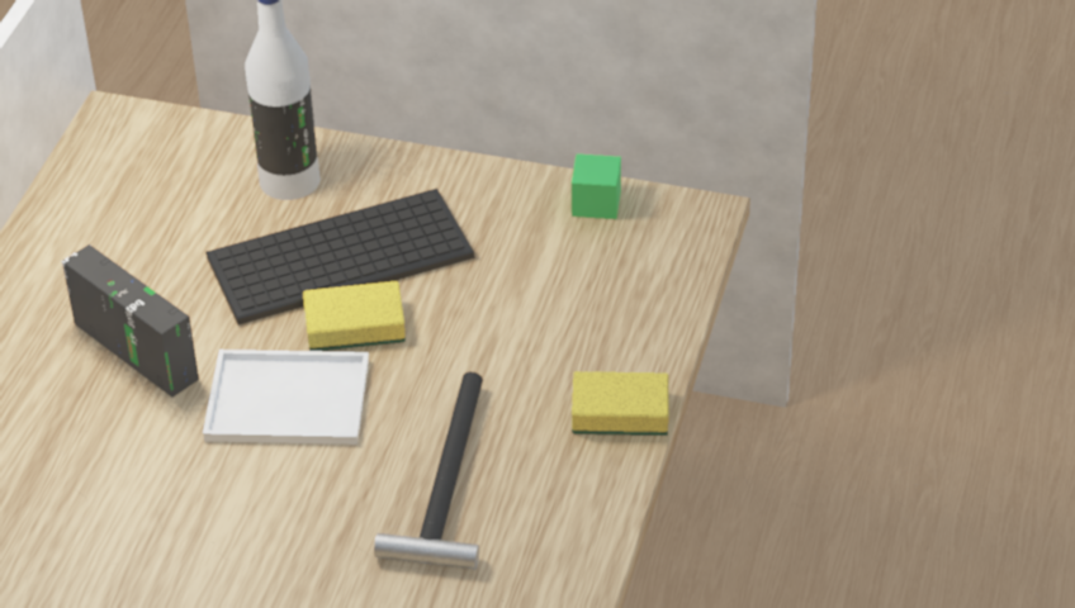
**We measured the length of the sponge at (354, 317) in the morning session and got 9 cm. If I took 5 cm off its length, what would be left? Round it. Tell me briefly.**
Going by the figure you gave, it's 4 cm.

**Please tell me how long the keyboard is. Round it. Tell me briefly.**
24 cm end to end.

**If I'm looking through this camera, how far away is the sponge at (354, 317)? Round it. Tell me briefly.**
That's 232 cm.

